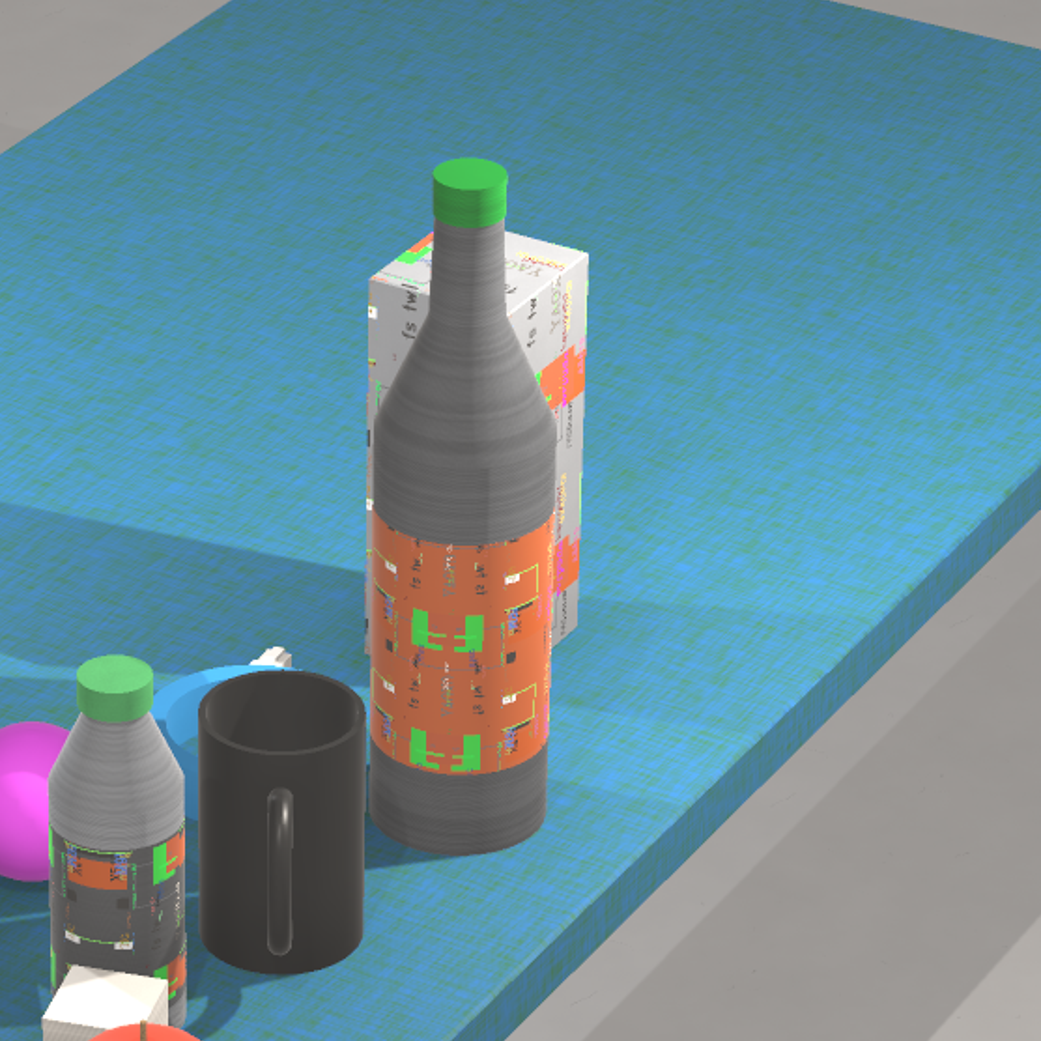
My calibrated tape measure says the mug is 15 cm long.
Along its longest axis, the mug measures 15 cm.
